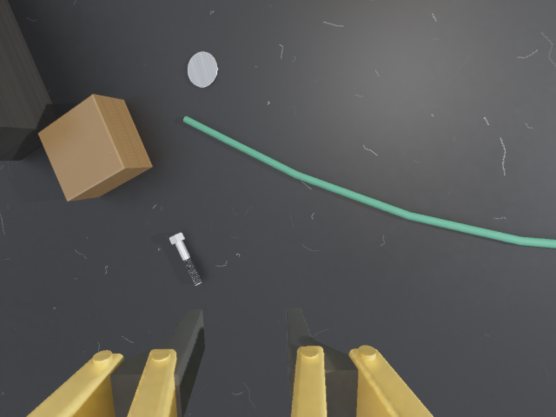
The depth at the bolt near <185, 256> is 0.258 m.
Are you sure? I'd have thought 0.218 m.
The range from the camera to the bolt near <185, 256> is 0.258 m.
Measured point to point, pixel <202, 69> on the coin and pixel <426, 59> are 0.138 m apart.
